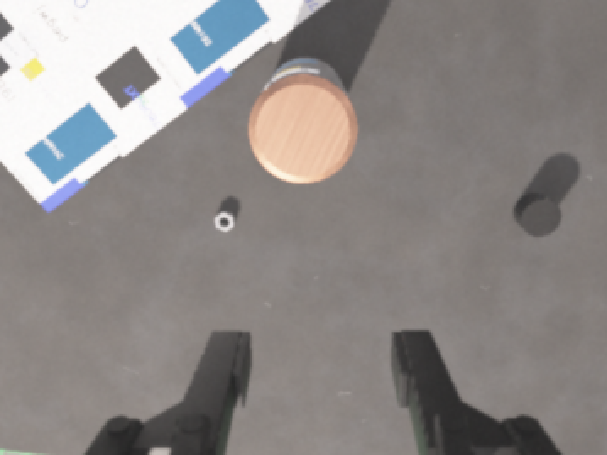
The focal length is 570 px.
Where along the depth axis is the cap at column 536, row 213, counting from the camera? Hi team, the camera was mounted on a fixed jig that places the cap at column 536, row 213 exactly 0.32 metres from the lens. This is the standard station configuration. 0.32 metres.
